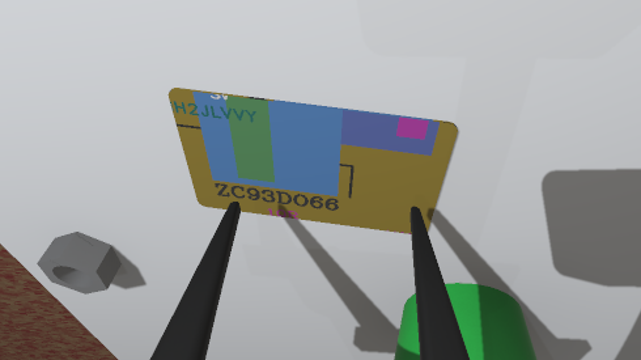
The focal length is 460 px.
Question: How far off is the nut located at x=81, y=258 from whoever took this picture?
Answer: 20 cm

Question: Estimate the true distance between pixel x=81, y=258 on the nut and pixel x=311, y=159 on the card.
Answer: 11.7 cm

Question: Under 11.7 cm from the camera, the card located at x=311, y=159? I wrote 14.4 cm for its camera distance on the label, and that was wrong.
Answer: Nope

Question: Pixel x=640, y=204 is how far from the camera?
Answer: 13.9 cm

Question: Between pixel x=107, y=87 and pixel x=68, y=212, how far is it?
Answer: 7.8 cm

